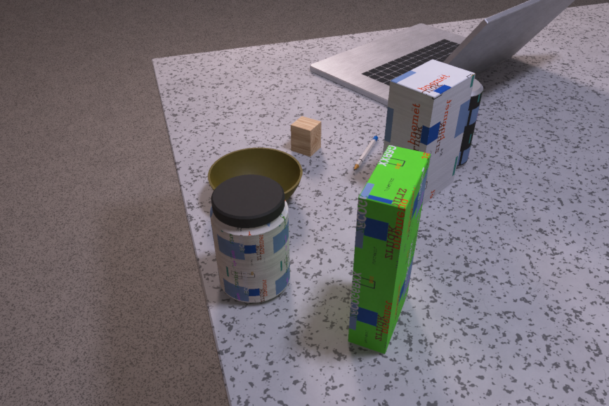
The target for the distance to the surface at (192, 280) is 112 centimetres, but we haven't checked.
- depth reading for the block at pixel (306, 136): 79 centimetres
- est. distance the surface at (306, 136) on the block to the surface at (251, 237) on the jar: 31 centimetres
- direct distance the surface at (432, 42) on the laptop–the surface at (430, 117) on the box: 59 centimetres
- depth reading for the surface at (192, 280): 156 centimetres
